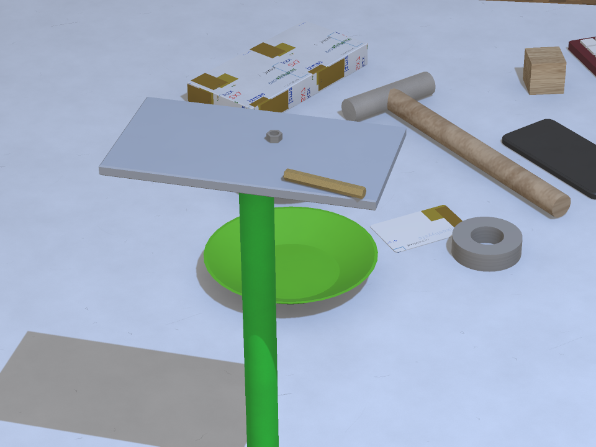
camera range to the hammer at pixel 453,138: 1.761 m
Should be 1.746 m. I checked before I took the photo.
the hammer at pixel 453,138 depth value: 1.746 m
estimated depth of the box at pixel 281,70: 1.861 m
